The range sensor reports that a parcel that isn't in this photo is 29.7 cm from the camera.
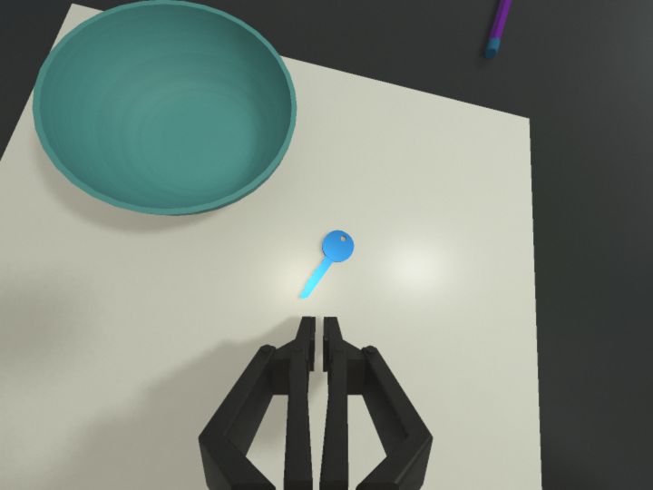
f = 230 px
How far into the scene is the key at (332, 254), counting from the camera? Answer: 15.5 cm
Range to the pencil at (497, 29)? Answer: 20.7 cm
